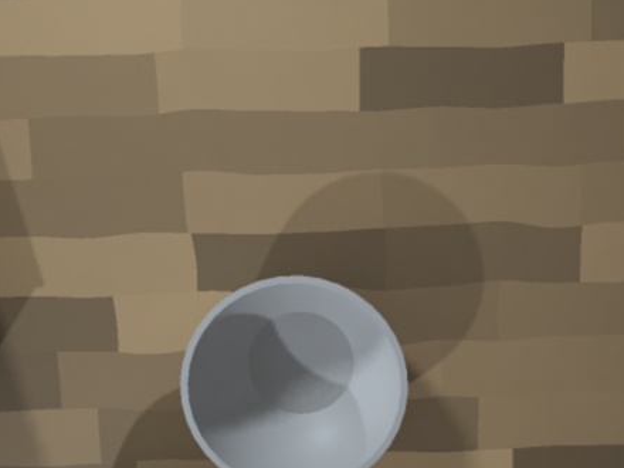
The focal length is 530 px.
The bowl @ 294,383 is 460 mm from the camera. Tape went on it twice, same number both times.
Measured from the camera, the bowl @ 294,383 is 460 mm away.
